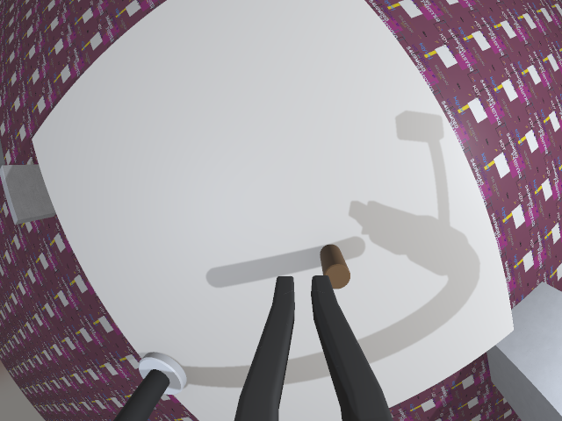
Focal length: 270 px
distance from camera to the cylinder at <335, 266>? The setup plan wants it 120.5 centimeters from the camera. 24.9 centimeters
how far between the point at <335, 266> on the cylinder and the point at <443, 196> 18.6 centimeters
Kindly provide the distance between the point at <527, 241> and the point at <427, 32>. 118.8 centimeters
